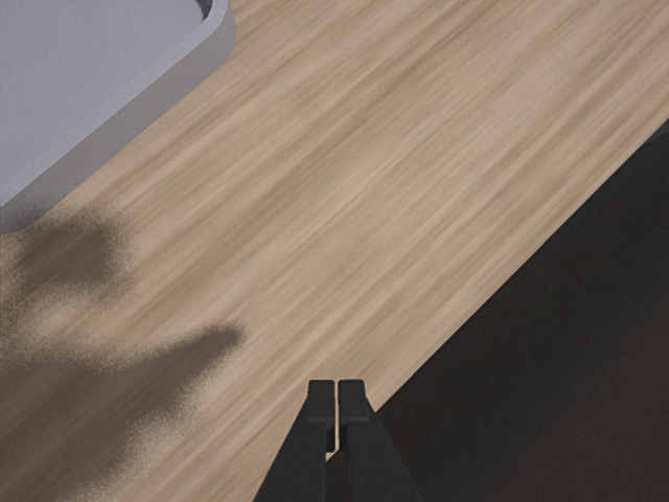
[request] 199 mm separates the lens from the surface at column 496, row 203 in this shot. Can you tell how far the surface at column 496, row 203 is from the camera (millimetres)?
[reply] 199
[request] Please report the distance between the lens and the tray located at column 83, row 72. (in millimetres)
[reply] 195
